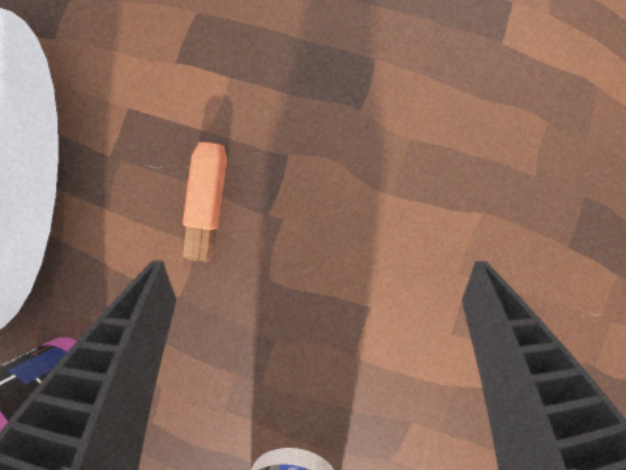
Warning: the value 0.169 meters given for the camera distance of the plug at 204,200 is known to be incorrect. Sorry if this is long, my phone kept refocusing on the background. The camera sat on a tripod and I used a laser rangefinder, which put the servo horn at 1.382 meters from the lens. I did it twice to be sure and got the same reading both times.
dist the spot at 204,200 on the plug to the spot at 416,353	0.12 meters
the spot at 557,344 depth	0.07 meters
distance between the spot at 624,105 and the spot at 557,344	0.169 meters
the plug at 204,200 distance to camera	0.173 meters
